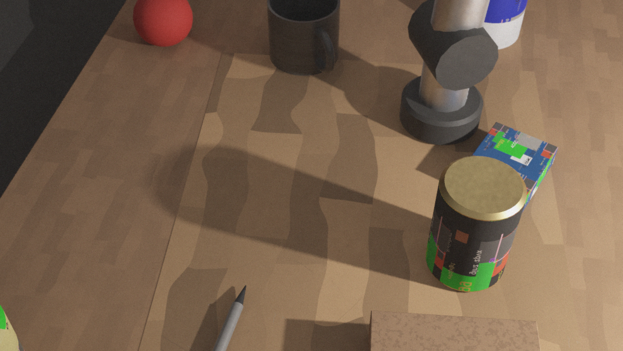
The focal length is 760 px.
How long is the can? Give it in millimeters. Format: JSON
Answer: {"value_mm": 125}
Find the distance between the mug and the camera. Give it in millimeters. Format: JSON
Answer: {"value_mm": 871}
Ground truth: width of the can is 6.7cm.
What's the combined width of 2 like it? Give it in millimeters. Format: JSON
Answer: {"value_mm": 134}
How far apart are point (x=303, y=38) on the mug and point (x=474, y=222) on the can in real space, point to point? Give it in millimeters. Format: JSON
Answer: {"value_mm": 325}
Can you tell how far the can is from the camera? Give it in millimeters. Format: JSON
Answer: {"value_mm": 586}
